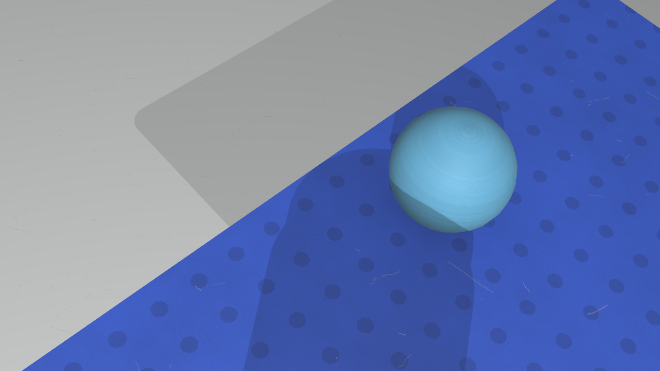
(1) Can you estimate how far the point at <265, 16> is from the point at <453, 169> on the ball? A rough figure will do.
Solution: 1.12 meters
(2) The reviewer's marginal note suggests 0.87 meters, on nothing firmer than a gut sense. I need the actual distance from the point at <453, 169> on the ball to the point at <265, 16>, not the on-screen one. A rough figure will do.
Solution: 1.12 meters
